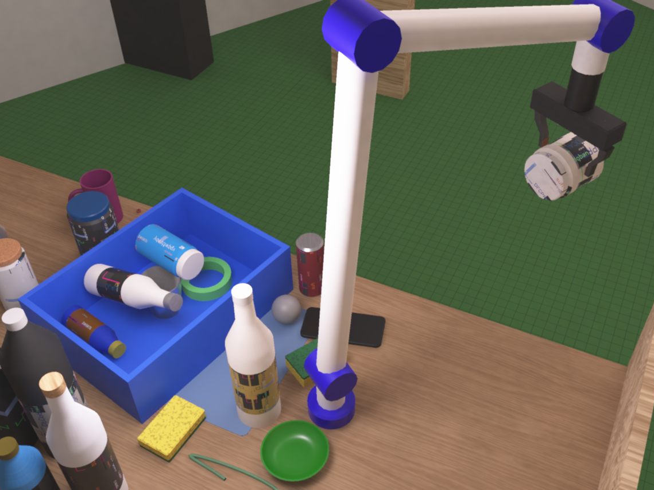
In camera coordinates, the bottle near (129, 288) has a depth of 130.5 cm.
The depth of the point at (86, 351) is 122.7 cm.
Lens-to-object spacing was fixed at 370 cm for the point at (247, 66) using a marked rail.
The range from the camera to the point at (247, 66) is 370 cm.
